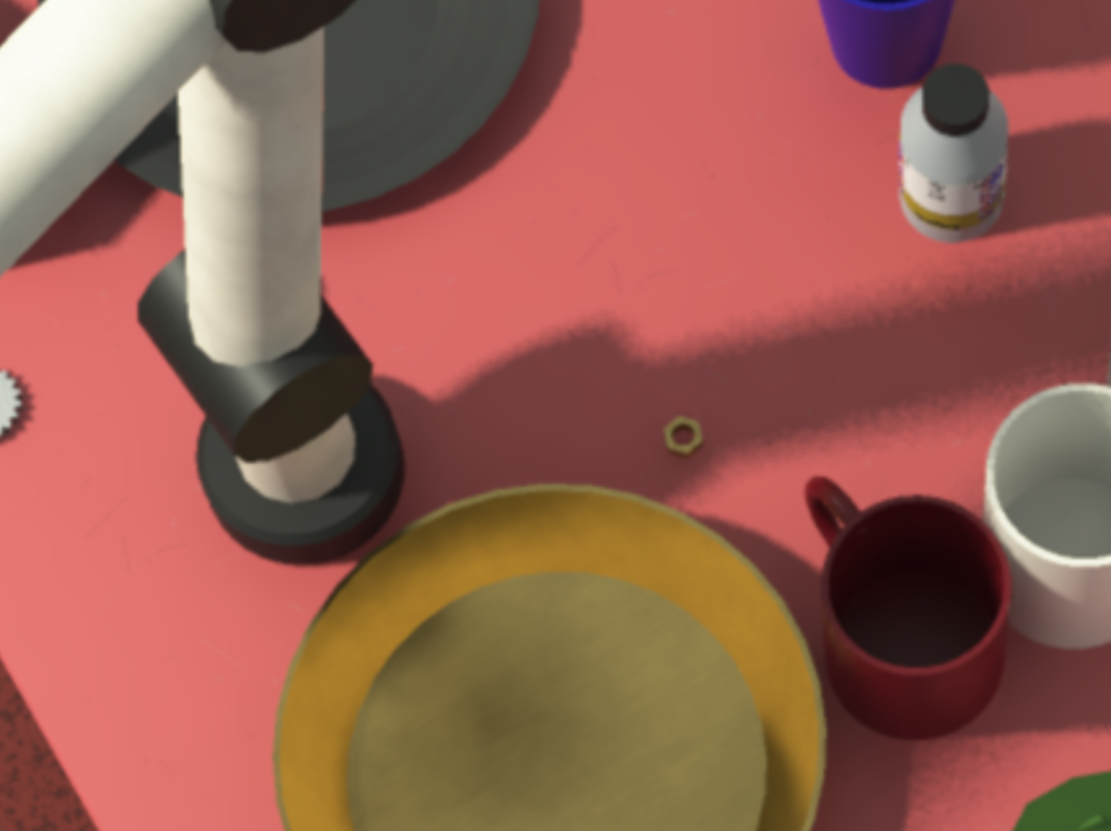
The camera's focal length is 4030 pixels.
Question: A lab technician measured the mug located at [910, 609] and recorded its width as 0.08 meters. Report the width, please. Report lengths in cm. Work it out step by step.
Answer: Actual size = 8.0 cm (your figure)
No estimate is needed, so the answer is 8.0 cm.
